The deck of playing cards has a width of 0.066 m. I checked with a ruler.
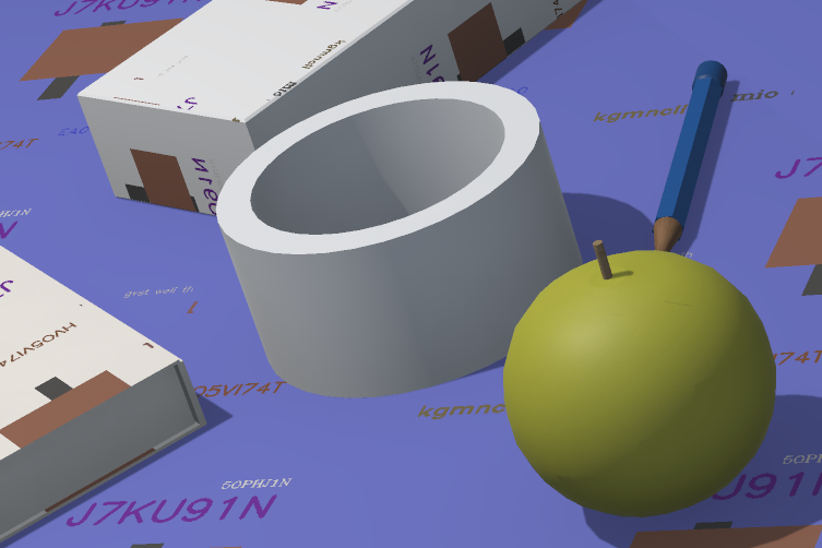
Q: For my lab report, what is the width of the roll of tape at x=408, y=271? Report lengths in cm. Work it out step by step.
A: Distance from the camera ≈ 98.0 cm
Edge pixels: (244, 292), (559, 187)
Span in the image = √((559 - 244)² + (292 - 187)²) = 332 px
Focal length ≈ 3450 px
True span = distance from the camera · span in the image / focal length = 98.0 · 332 / 3450 = 9.4 cm
